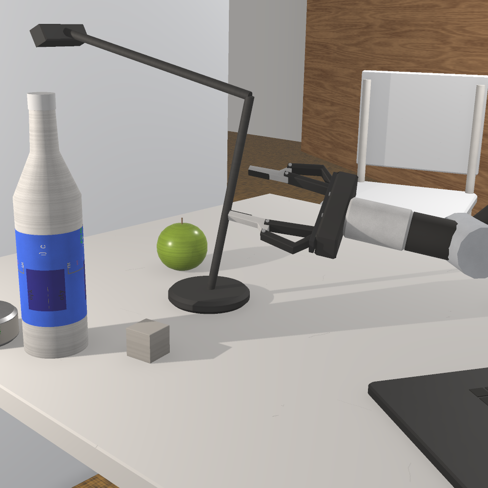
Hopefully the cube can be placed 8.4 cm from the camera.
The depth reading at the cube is 84 cm.
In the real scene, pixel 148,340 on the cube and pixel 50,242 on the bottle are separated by 15.6 cm, point to point.
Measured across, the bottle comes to 7.4 cm.
